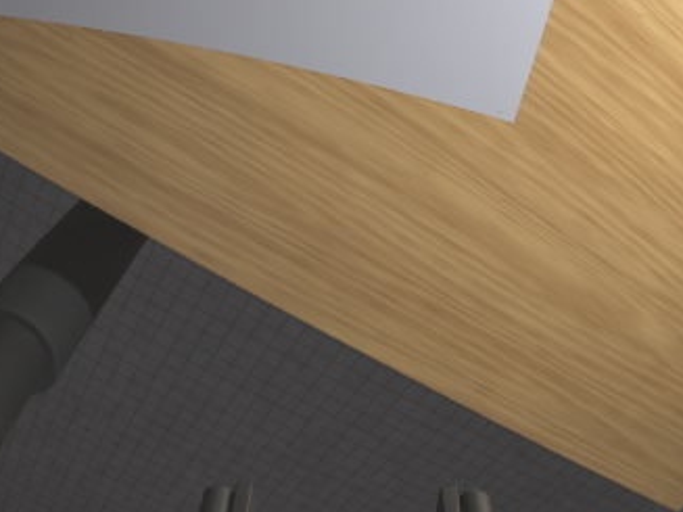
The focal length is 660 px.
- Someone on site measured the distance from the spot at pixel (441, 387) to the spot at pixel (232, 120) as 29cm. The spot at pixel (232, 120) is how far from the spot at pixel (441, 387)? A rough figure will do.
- 29cm
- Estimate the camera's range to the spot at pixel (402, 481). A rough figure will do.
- 188cm
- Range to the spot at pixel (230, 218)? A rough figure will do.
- 50cm
